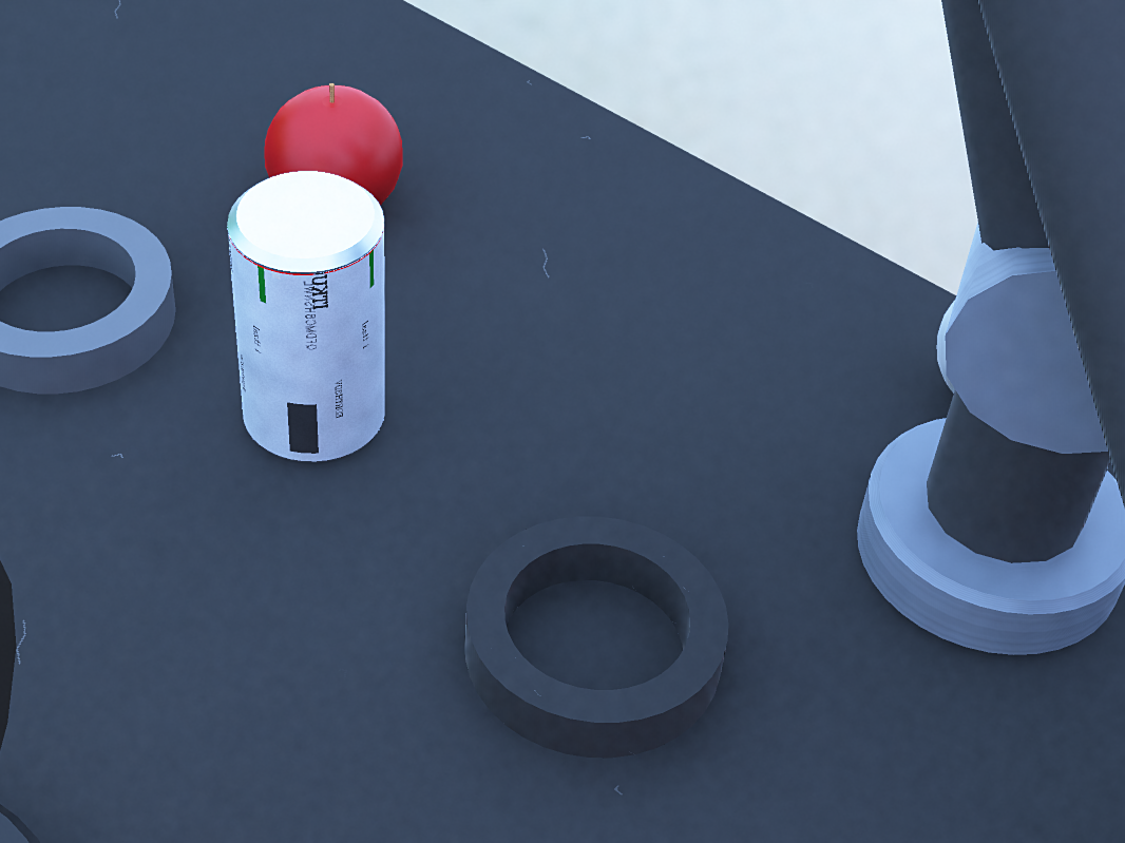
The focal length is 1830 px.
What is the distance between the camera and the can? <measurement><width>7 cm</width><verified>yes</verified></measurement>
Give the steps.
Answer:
Physical span = 7.0 cm (as stated)
Edge pixels: (235, 317), (383, 316)
Span in pixels = √((383 - 235)² + (317 - 316)²) = 148 px
Depth = focal length · physical span / span in pixels = 1830 · 7.0 / 148 = 86.6 cm
